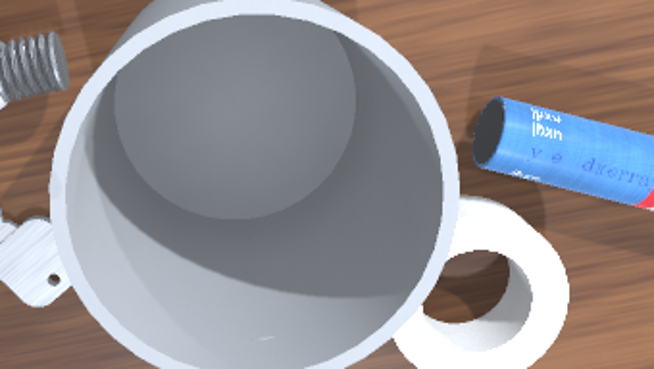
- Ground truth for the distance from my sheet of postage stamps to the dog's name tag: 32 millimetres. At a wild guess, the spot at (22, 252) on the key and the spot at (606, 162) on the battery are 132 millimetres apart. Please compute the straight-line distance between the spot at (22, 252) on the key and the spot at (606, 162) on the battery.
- 171 millimetres
